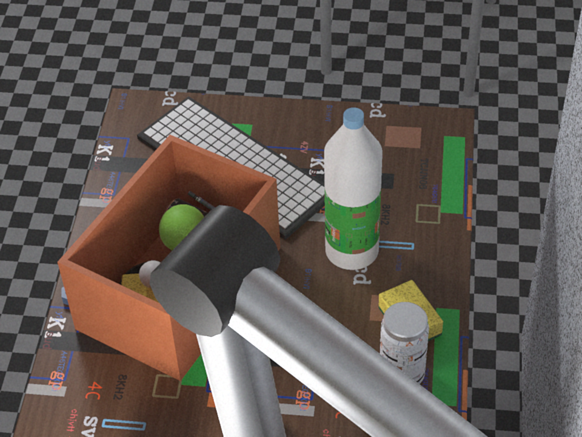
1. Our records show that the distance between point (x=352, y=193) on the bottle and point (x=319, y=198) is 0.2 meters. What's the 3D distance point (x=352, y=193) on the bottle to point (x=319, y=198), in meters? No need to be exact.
0.2 meters
